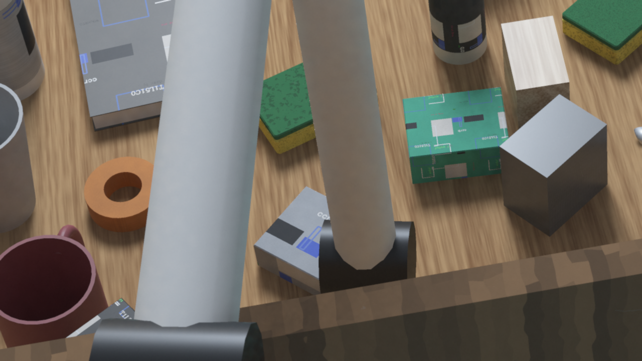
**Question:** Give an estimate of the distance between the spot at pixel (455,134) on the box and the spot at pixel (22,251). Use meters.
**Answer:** 0.365 m

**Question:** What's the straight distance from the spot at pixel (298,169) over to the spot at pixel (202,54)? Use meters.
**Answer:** 0.815 m

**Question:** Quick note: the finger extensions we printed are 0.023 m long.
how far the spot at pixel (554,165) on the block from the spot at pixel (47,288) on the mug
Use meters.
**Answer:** 0.403 m

